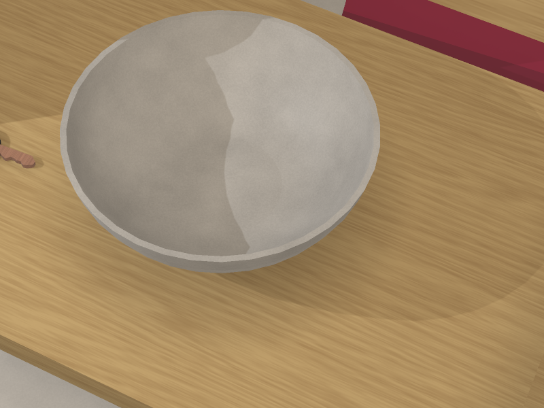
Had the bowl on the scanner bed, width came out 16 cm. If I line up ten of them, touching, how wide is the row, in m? 1.6 m
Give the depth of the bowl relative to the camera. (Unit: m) 0.715 m
